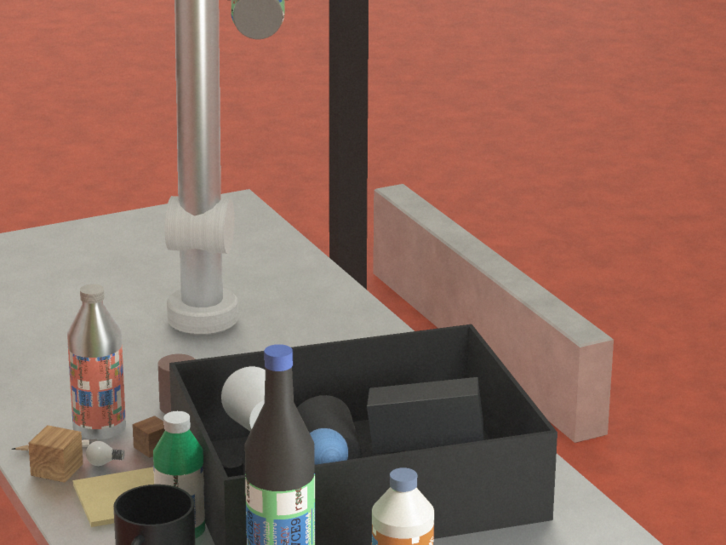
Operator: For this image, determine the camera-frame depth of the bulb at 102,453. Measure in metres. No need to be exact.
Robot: 2.5 m
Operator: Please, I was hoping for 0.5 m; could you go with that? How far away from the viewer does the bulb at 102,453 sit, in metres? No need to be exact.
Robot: 2.5 m
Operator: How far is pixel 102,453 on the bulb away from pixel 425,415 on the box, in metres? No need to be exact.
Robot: 0.4 m
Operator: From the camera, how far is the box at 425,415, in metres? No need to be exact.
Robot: 2.4 m
